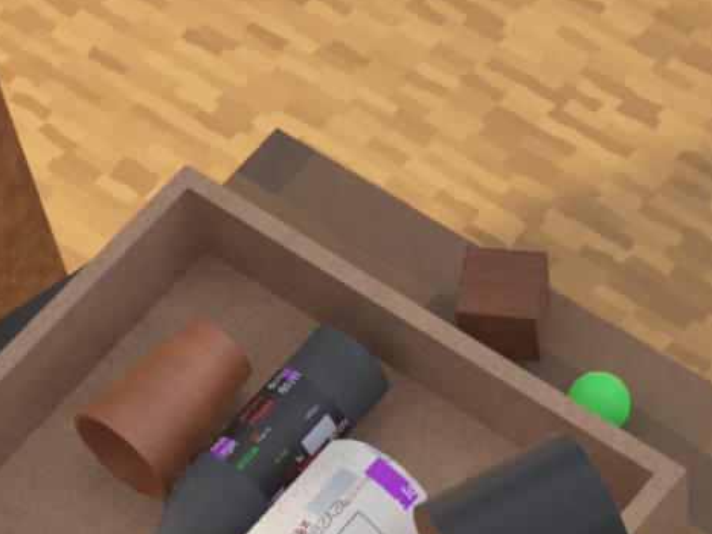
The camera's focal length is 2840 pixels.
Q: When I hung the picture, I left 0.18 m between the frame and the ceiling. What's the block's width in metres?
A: 0.06 m
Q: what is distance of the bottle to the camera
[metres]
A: 1.74 m
